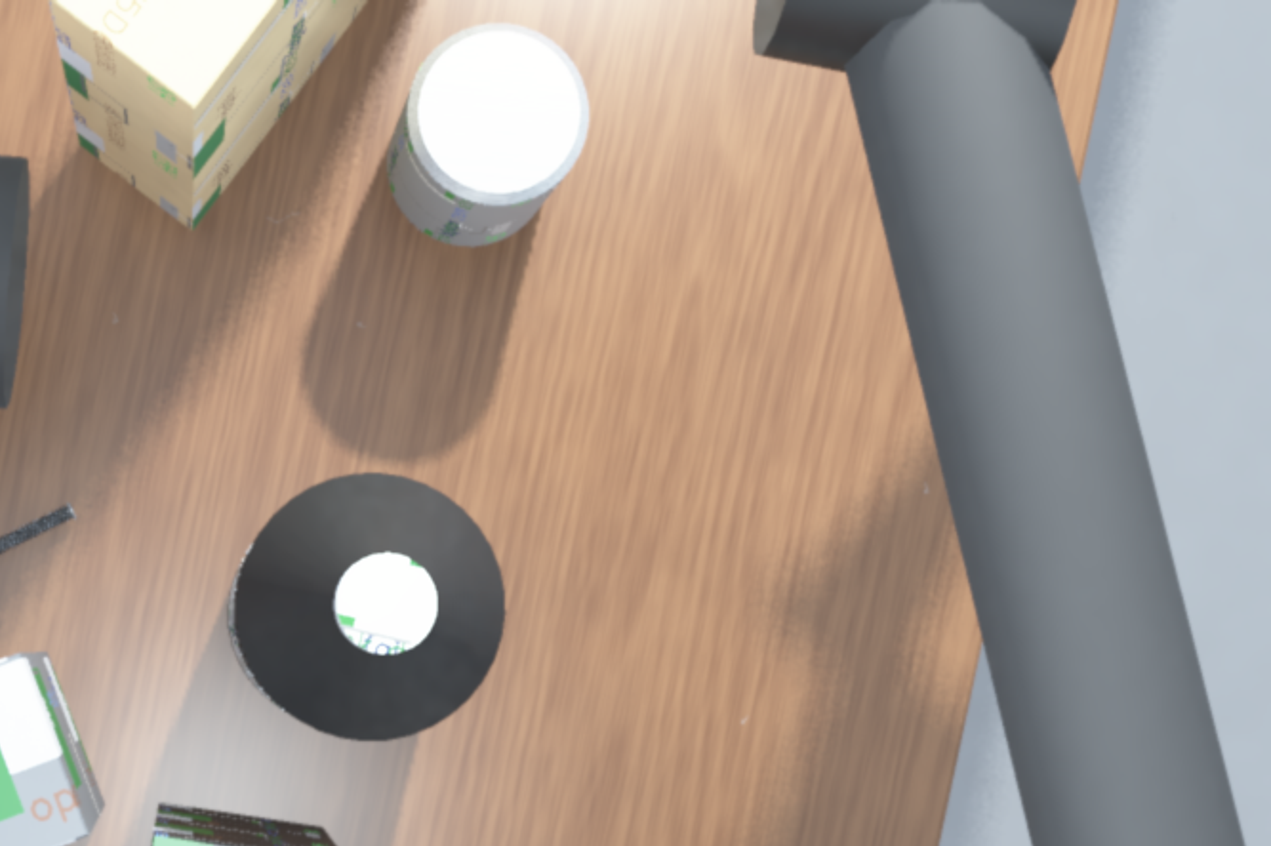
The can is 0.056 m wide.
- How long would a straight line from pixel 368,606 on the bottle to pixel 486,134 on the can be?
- In the real scene, pixel 368,606 on the bottle and pixel 486,134 on the can are separated by 0.229 m, point to point.
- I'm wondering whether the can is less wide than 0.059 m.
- yep
